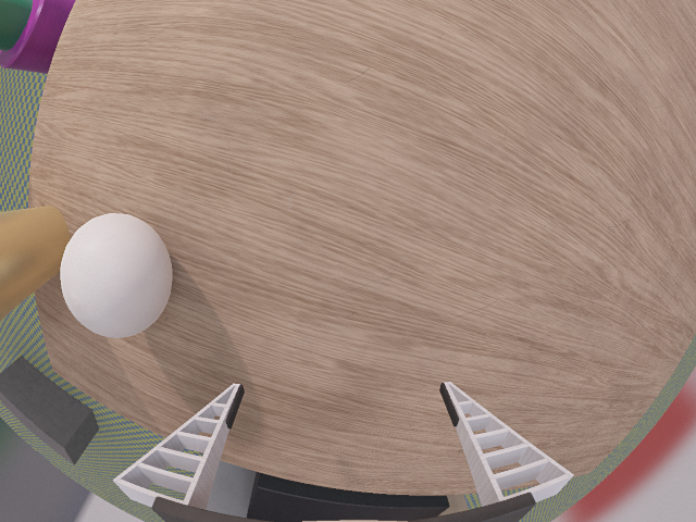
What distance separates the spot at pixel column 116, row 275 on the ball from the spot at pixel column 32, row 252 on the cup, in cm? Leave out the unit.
11
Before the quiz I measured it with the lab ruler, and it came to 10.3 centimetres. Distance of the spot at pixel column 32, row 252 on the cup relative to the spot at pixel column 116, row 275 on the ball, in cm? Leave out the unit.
10.3
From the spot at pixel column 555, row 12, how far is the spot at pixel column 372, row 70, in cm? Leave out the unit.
14.3
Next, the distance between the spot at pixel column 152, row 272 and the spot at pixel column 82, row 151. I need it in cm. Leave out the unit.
12
